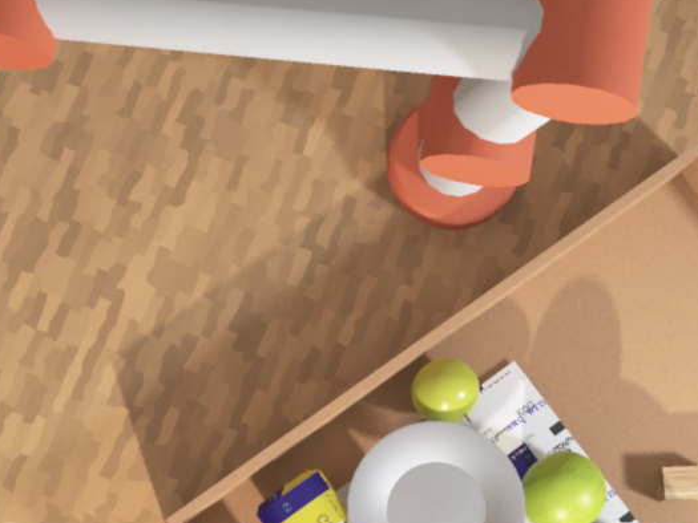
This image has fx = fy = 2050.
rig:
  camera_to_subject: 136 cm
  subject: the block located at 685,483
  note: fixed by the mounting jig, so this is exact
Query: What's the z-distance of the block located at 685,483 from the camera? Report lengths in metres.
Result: 1.36 meters.
